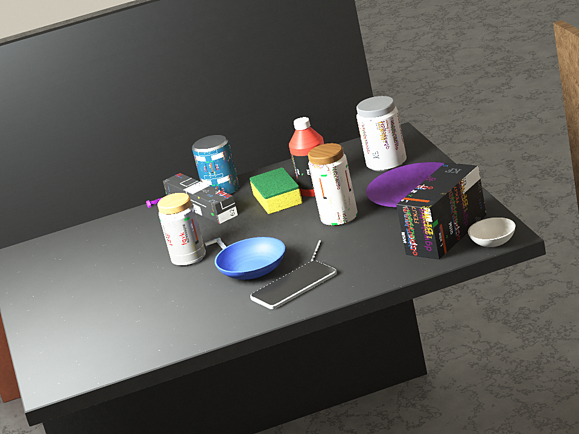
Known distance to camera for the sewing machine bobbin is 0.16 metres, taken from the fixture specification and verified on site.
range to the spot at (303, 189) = 2.8 metres
